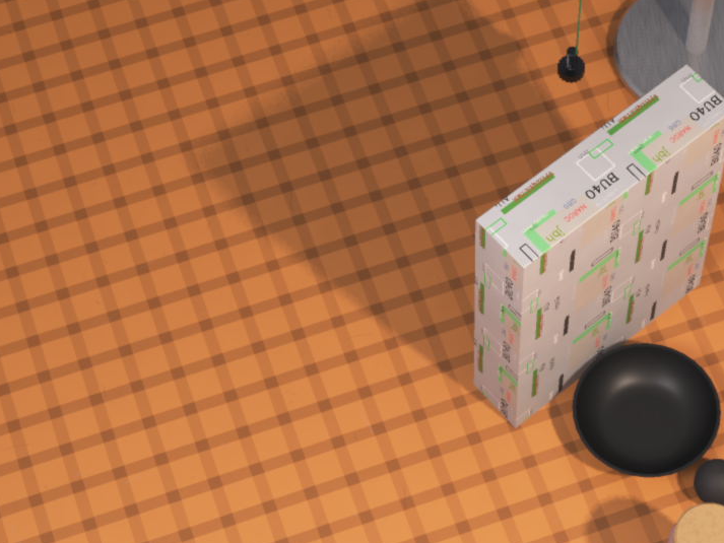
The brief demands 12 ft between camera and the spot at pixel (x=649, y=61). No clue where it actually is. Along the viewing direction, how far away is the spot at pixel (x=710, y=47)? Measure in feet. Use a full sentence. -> The spot at pixel (x=710, y=47) sits 6.4 ft from the camera.
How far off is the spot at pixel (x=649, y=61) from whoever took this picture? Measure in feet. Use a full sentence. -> Relative to the camera, the spot at pixel (x=649, y=61) sits at a depth of 6.4 ft.
